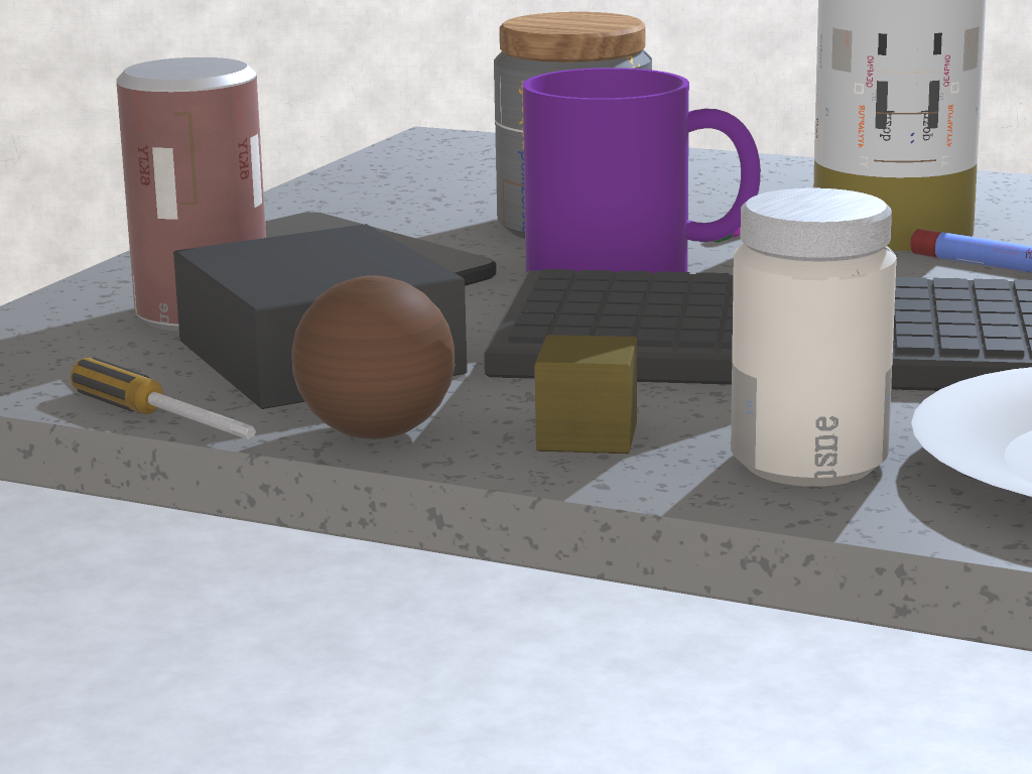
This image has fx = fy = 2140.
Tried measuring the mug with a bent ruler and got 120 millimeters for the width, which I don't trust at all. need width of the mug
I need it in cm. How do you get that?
Distance from the camera ≈ 107.4 cm
Edges: (525, 172), (760, 167)
Size in the image = √((760 - 525)² + (172 - 167)²) = 235 px
Real size = distance from the camera · size in the image / focal length = 107.4 · 235 / 2140 = 11.8 cm
